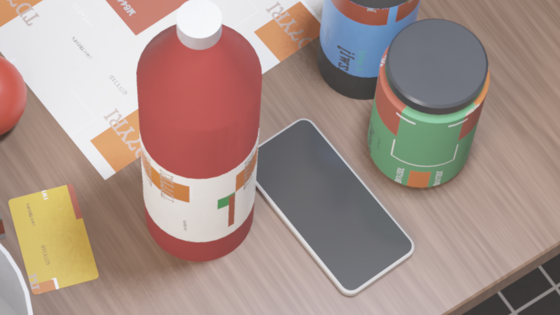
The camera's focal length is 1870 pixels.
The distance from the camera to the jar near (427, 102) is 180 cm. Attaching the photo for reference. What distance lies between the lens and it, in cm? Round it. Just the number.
180

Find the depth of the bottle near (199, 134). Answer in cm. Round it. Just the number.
165

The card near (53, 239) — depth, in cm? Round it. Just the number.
192

